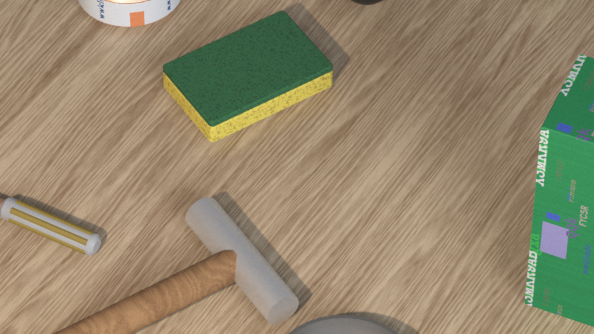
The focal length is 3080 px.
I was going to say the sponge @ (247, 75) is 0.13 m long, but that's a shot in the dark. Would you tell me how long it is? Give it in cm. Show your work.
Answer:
Distance ≈ 233.4 cm
Opposite edges: (180, 107), (314, 43)
Span in the image = √((314 - 180)² + (107 - 43)²) = 148 px
True span = distance × span in the image / focal length = 233.4 × 148 / 3080 = 11.2 cm
